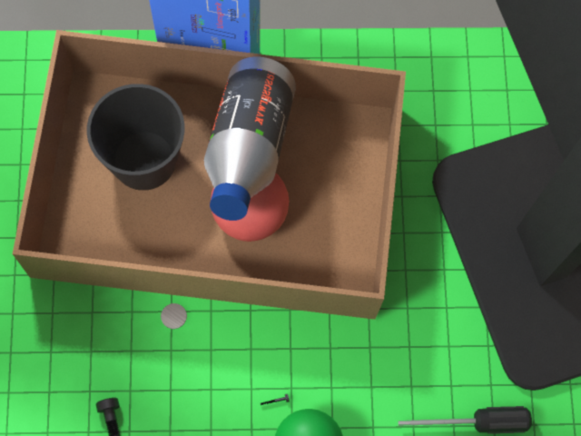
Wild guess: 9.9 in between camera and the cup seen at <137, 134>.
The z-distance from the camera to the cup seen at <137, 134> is 41.5 in.
